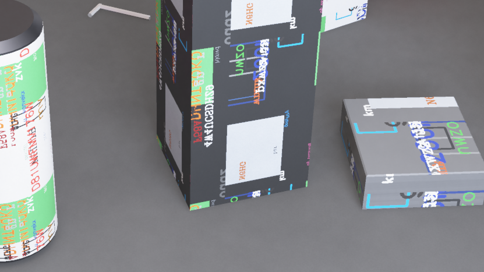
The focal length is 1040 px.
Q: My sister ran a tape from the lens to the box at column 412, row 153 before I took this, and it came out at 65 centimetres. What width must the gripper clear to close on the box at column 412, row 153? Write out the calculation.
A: Depth ≈ 65.0 cm (given)
Edge pixels: (346, 154), (478, 149)
Apparent size = √((478 - 346)² + (154 - 149)²) = 132 px
True size = depth × apparent size / focal length = 65.0 × 132 / 1040 = 8.2 cm
